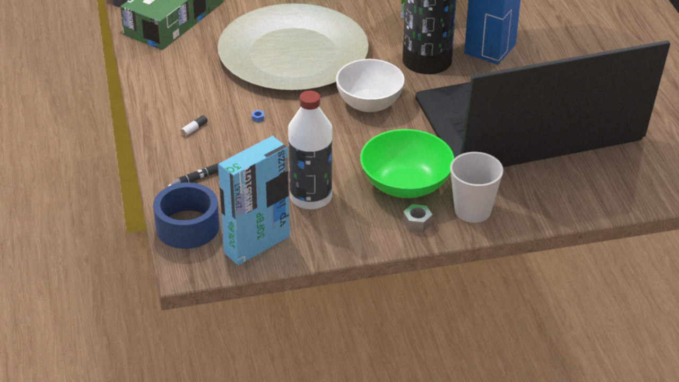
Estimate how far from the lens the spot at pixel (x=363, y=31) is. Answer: 2.48 m
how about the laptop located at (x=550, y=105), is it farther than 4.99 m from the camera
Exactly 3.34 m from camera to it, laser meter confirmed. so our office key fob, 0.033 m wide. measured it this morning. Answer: no
